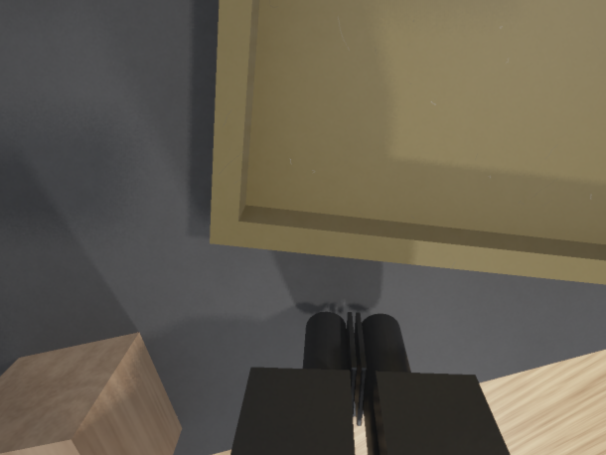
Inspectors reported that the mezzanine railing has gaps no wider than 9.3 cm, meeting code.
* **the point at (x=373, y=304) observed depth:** 13.4 cm
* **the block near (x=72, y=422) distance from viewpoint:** 10.5 cm
